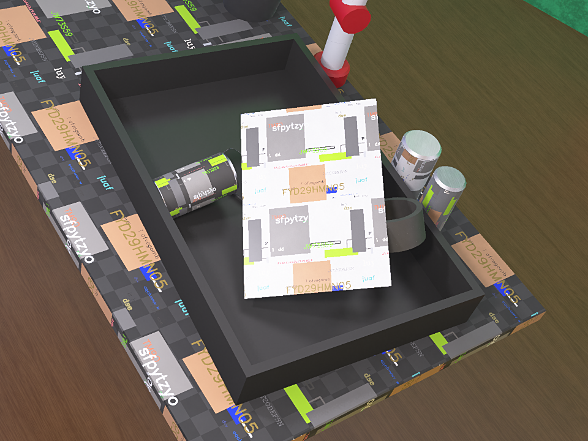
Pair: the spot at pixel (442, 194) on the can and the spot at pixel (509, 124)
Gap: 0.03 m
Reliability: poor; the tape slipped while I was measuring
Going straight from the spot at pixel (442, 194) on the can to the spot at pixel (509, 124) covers 1.94 m.
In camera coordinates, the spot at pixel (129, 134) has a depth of 1.49 m.
